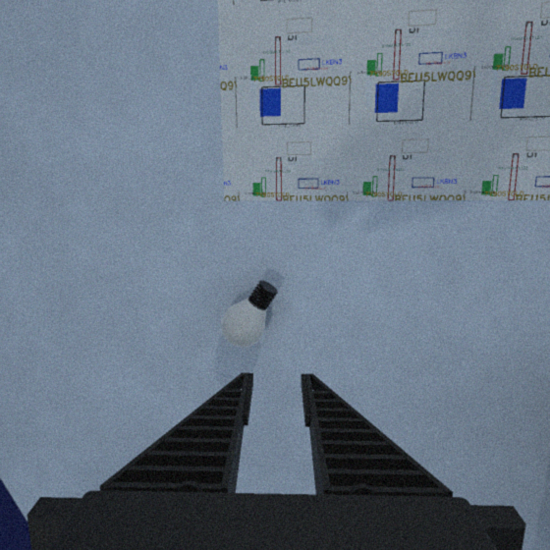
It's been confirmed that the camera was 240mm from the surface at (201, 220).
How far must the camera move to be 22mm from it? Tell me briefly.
Going by the figure you gave, it's 218mm.
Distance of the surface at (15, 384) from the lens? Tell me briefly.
Along the camera's viewing axis, the surface at (15, 384) is 282mm out.
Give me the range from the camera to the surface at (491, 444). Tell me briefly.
The depth of the surface at (491, 444) is 241mm.
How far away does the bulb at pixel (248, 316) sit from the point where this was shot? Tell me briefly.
Seen from the camera, the bulb at pixel (248, 316) lies at a depth of 226mm.
